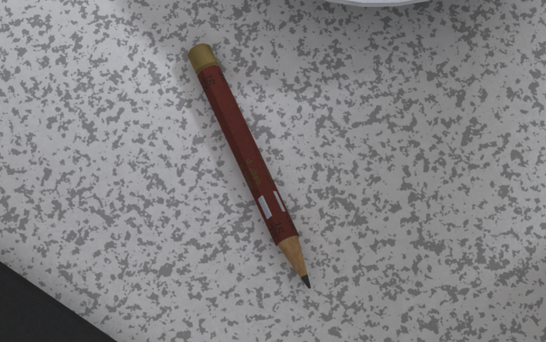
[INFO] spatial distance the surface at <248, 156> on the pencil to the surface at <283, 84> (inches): 1.2
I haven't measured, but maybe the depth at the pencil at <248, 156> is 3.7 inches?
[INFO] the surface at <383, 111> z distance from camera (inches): 15.8
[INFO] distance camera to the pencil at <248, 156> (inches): 15.3
